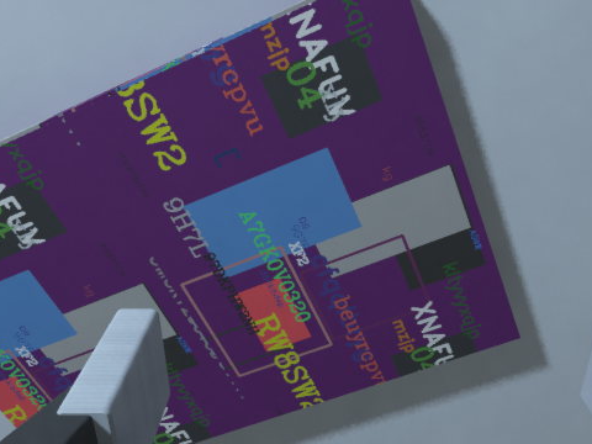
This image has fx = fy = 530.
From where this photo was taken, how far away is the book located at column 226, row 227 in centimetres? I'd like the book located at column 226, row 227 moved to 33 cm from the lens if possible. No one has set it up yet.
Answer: 16.4 centimetres
